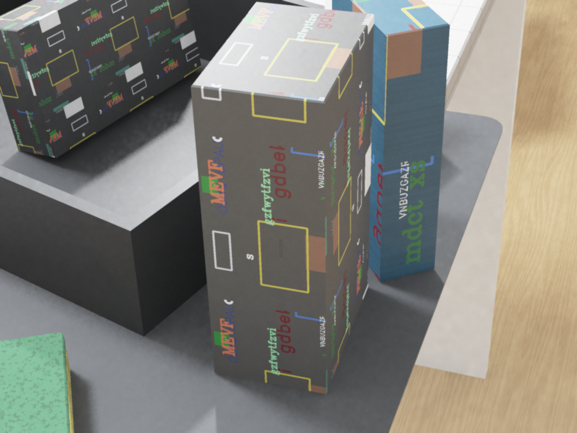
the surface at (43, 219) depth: 64.3 centimetres
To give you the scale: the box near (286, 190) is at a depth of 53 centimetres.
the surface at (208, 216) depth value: 55.3 centimetres
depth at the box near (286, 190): 53 centimetres
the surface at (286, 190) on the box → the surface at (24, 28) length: 30 centimetres
